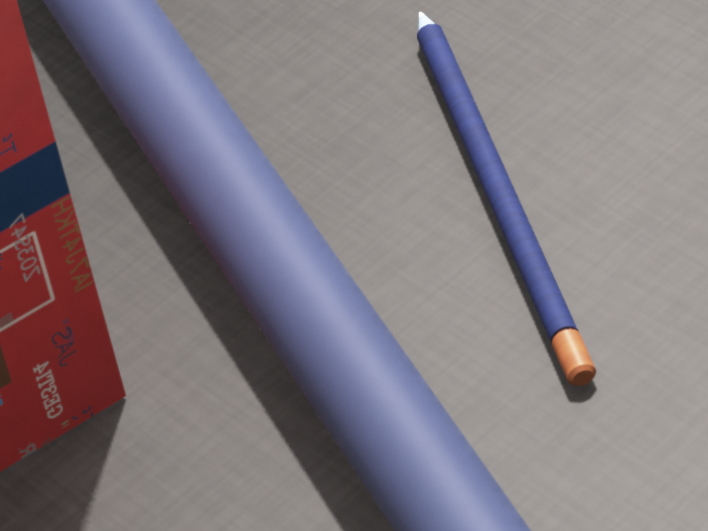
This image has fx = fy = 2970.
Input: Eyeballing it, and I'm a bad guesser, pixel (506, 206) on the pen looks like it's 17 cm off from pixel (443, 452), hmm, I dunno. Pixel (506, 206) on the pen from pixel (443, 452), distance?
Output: ~9 cm
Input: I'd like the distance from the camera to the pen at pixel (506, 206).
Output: ~72 cm
